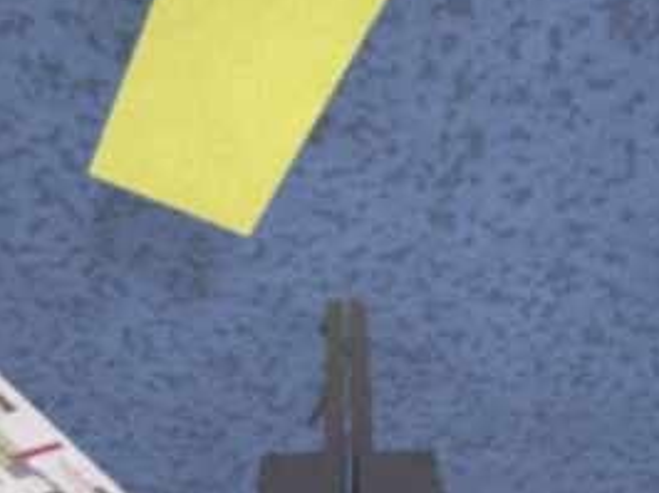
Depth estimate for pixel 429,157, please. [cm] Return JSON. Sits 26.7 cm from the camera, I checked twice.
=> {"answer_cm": 26.7}
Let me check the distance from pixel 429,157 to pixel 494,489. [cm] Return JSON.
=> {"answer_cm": 24.6}
